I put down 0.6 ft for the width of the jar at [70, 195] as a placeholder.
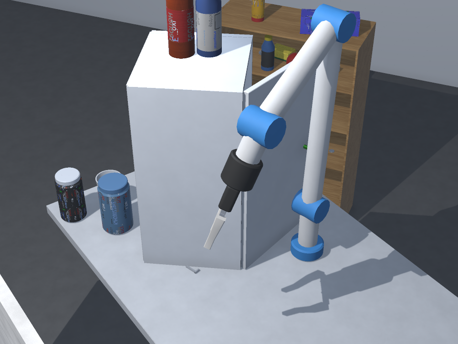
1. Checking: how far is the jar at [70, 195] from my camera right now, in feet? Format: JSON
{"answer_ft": 6.2}
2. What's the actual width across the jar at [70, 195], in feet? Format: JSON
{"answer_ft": 0.2}
